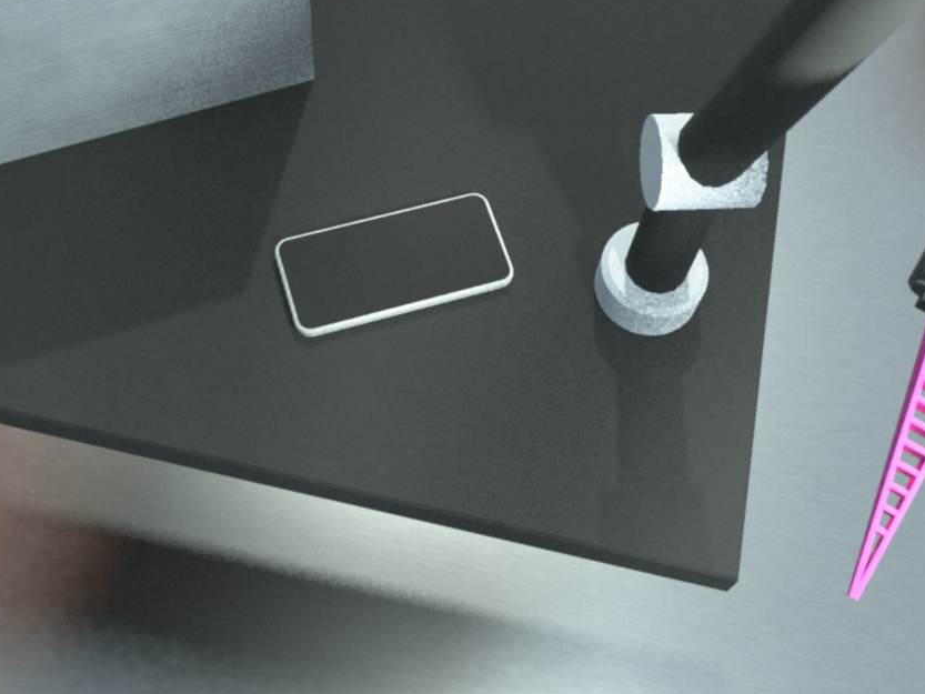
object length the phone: 14.4 cm.
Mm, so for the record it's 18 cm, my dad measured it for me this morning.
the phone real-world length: 18 cm.
